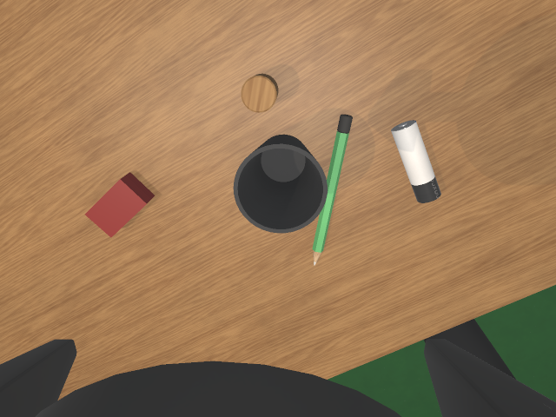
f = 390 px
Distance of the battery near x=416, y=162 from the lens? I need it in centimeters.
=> 32 centimetres
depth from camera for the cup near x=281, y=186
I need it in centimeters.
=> 34 centimetres
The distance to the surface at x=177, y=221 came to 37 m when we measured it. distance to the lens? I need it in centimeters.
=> Roughly 37 centimetres. The 37 m figure must have the wrong number or unit.
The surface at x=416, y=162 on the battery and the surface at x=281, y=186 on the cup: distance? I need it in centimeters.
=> 12 centimetres
